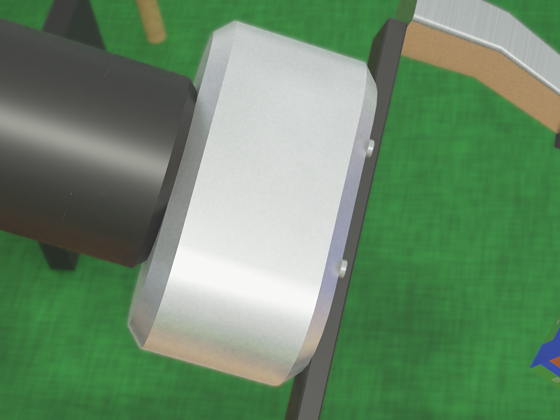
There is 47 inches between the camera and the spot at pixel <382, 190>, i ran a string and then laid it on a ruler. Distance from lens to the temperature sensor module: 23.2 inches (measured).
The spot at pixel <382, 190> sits 47 inches from the camera.
